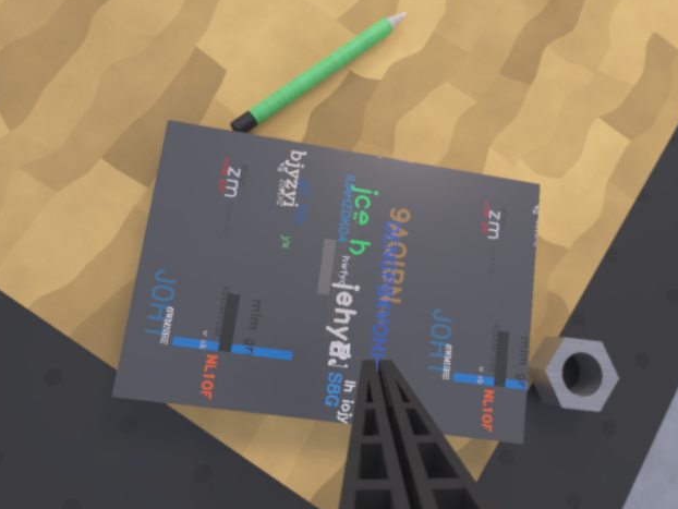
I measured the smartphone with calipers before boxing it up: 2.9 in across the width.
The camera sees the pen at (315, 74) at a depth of 10.9 in.
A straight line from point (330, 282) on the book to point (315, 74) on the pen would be 5 in long.
